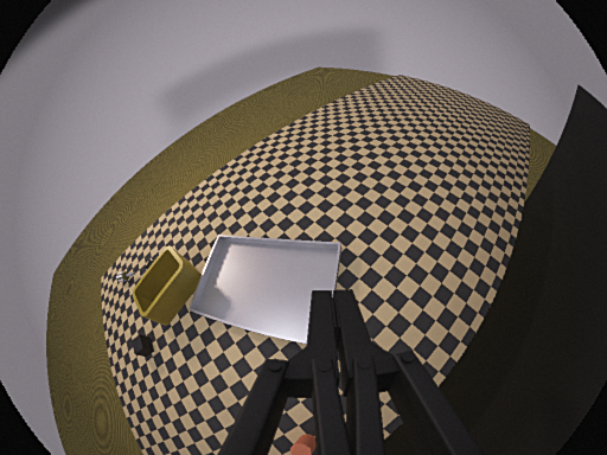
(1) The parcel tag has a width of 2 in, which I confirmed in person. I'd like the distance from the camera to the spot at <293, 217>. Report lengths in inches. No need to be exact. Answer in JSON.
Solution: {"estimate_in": 16}
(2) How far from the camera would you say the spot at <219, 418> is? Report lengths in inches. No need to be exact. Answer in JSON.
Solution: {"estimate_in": 8}
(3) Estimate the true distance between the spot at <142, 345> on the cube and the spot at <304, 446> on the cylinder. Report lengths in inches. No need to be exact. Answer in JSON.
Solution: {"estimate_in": 13}
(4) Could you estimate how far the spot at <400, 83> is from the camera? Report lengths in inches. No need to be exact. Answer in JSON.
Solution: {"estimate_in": 29}
